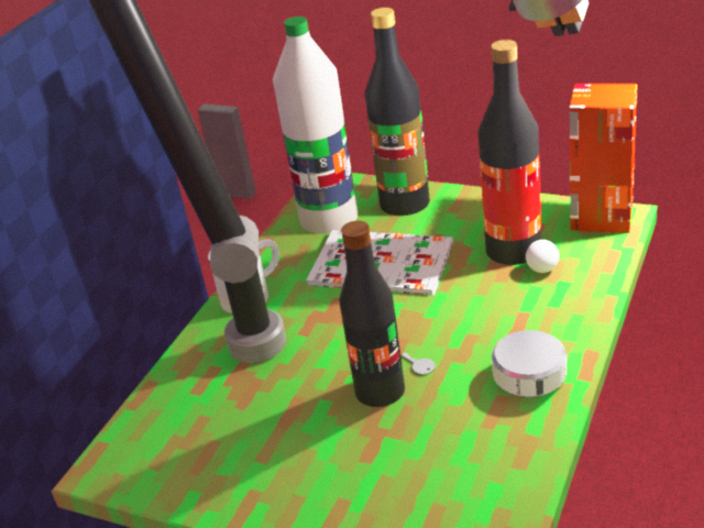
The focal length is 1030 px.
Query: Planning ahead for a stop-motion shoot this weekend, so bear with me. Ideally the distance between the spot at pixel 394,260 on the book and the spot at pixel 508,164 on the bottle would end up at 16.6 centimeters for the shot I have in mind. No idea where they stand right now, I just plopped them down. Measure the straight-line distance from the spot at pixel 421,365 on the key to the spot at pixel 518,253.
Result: About 23.5 centimeters.
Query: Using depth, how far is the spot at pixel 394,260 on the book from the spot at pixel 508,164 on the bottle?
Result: Roughly 21.9 centimeters in a straight line.
